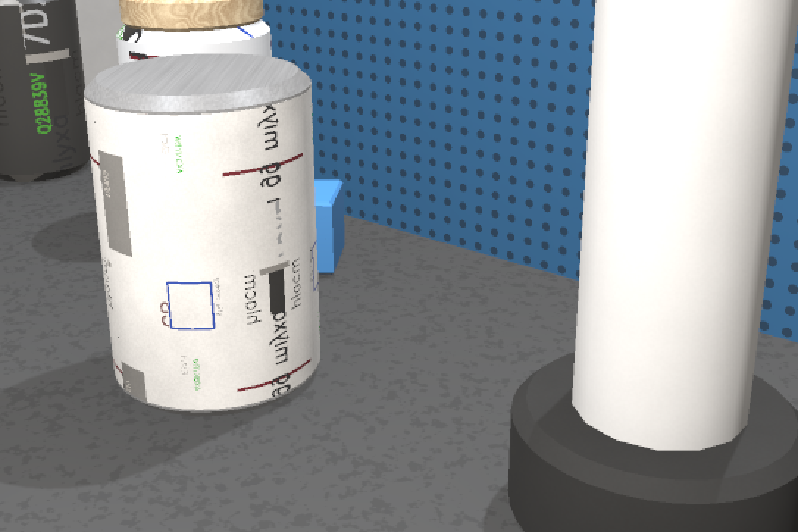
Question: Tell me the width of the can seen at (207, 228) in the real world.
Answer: 70 millimetres

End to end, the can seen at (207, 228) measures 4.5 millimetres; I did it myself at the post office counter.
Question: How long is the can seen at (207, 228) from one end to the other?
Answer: That 4.5 millimetres doesn't fit this picture. I'd estimate 122 millimetres.

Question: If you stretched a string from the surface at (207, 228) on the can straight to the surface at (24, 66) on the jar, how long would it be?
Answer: 296 millimetres

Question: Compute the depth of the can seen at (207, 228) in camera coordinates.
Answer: 320 millimetres

